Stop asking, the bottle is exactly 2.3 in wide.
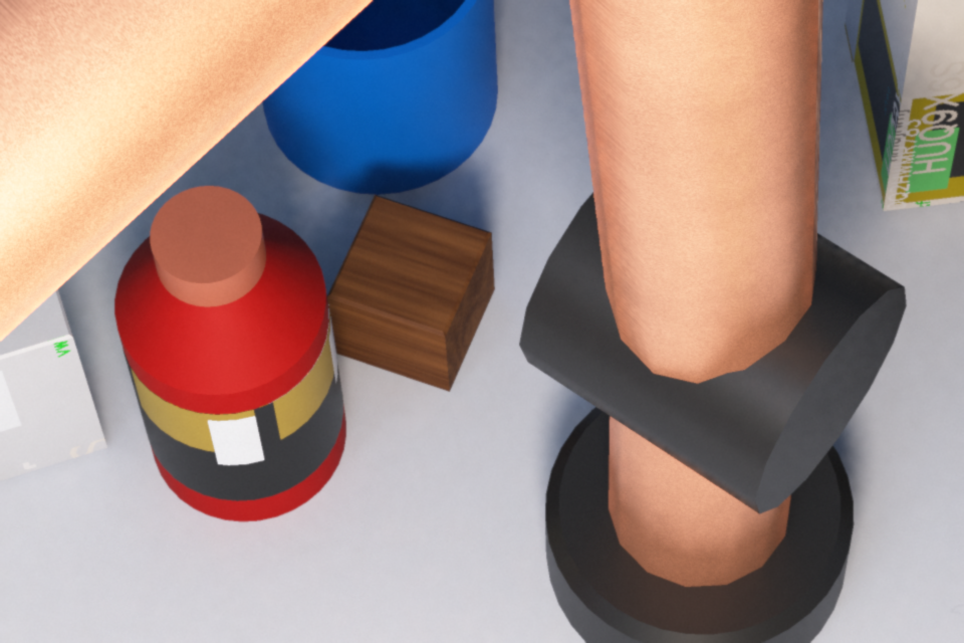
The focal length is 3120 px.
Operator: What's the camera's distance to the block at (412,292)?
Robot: 36.7 in
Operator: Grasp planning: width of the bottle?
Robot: 2.3 in
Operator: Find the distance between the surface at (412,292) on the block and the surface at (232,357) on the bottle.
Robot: 3.5 in
